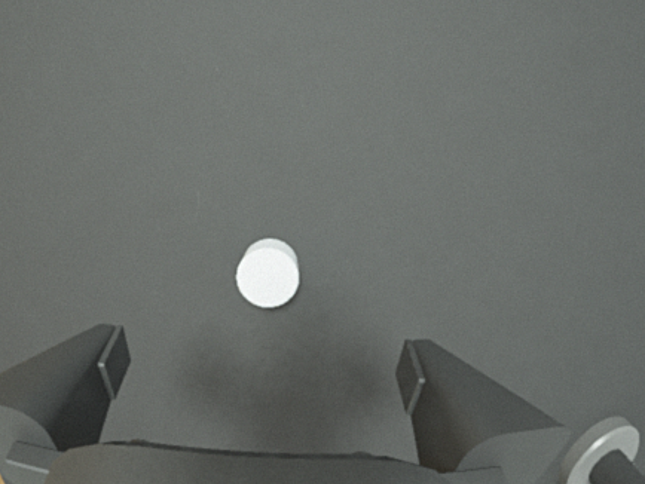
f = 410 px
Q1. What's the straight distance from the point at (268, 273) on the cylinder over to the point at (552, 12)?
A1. 25.3 centimeters

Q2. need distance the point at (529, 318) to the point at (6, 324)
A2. 38.2 centimeters

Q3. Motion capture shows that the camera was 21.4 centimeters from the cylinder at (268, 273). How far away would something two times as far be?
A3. 42.8 centimeters

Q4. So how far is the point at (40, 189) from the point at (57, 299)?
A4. 7.6 centimeters

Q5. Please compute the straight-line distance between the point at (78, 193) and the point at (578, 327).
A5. 36.2 centimeters

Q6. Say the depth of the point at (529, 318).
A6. 26 centimeters

